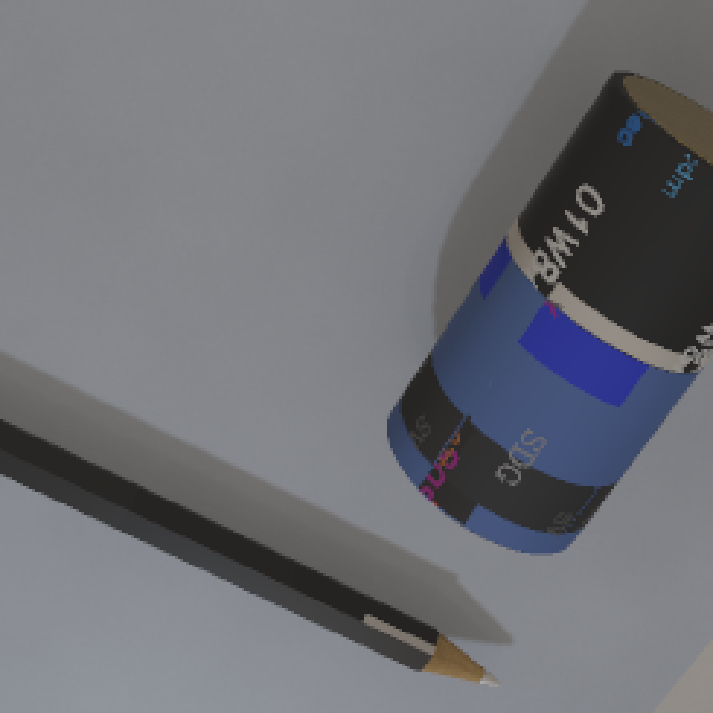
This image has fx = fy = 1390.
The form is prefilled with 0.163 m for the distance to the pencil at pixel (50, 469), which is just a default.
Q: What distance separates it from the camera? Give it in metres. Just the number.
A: 0.224
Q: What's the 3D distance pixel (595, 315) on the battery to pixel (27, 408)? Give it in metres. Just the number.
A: 0.098
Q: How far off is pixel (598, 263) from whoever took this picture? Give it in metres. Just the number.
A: 0.175
